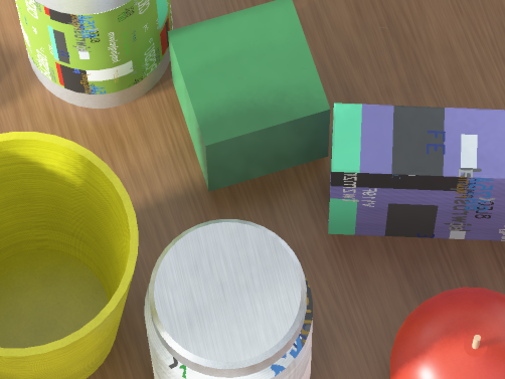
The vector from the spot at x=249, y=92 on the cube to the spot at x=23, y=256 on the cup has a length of 11.4 centimeters.
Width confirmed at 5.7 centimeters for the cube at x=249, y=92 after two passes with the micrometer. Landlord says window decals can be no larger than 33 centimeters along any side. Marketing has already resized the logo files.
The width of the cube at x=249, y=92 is 5.7 centimeters.
